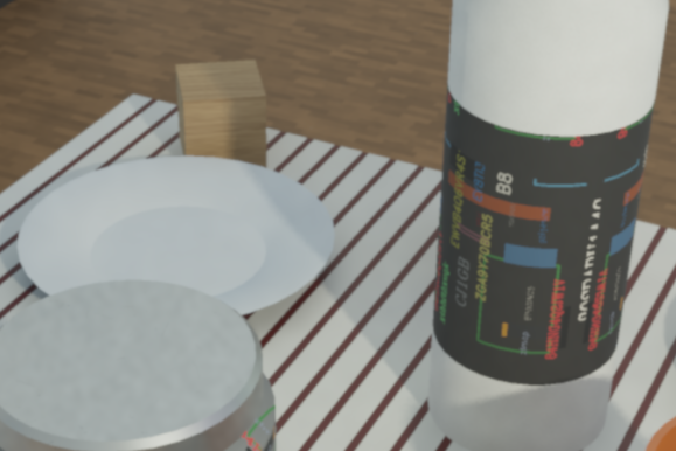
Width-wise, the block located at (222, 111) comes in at 4.5 cm.
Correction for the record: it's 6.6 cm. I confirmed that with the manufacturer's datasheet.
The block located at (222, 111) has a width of 6.6 cm.
